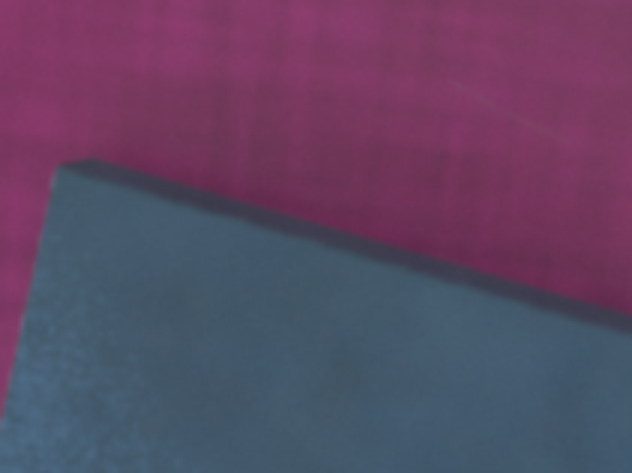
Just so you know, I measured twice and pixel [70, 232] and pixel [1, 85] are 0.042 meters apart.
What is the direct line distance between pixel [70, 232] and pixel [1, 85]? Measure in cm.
4.2 centimetres
